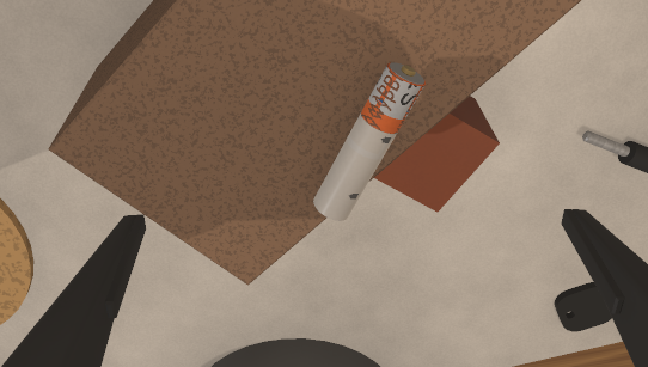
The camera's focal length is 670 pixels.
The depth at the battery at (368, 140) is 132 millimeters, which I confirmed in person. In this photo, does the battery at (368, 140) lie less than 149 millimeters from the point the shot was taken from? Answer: Yes
